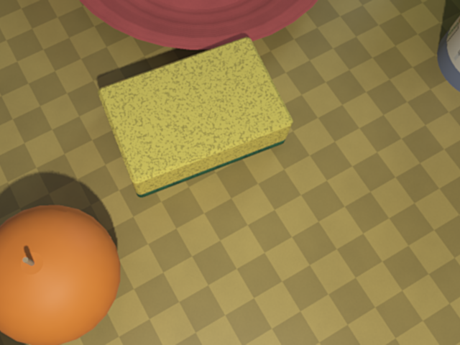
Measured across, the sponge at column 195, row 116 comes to 7.4 cm.
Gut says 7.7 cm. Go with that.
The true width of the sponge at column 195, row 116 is 7.4 cm.
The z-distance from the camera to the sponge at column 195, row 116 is 31 cm.
